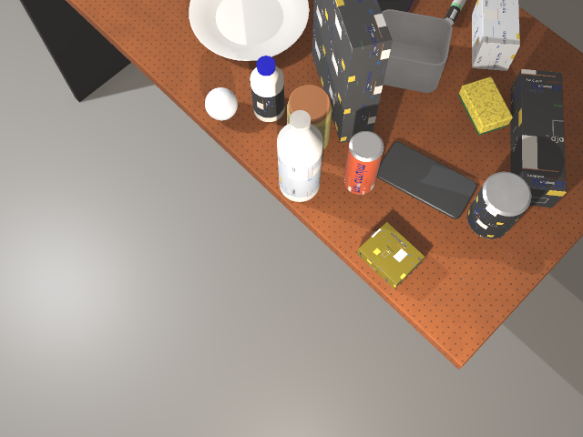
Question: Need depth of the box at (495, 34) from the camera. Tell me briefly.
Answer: Looks like 1186 mm.

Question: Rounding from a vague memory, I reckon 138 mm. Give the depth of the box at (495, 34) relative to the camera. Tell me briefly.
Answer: 1186 mm or so.

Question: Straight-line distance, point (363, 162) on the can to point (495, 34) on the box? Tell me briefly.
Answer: Around 365 mm, point to point.

